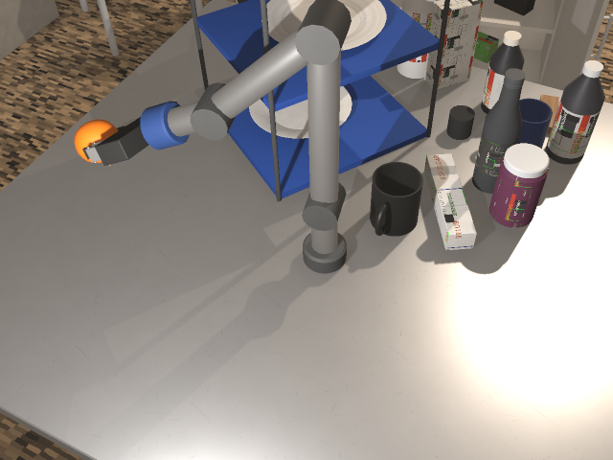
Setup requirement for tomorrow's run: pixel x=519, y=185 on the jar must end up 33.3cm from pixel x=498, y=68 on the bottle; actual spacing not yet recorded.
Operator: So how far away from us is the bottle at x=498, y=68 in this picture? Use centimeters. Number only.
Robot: 127.5
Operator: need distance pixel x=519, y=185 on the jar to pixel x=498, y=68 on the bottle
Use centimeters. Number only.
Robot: 29.6
